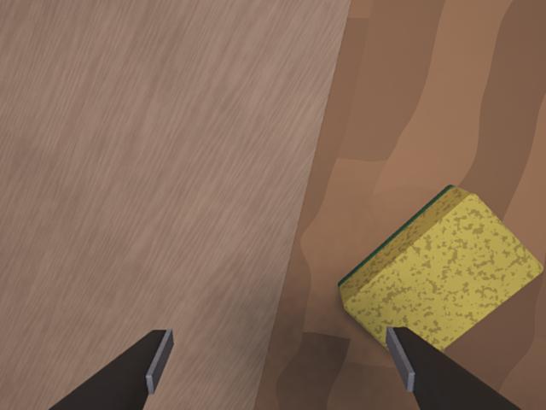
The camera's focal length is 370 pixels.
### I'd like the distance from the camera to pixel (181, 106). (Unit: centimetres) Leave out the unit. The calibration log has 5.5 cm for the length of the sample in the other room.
25.4

